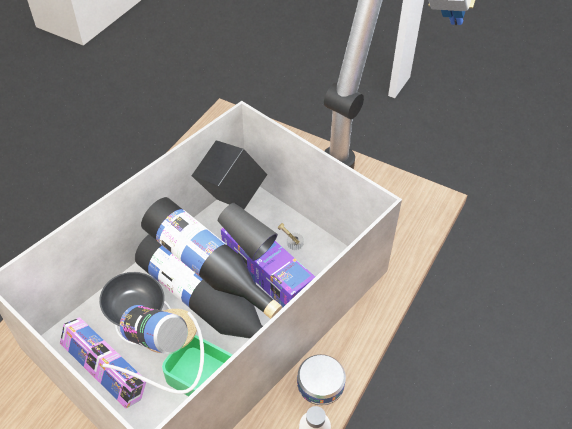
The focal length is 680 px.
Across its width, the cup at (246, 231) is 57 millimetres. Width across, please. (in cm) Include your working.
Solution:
Actual span = 5.7 cm (your figure)
Answer: 5.7 cm
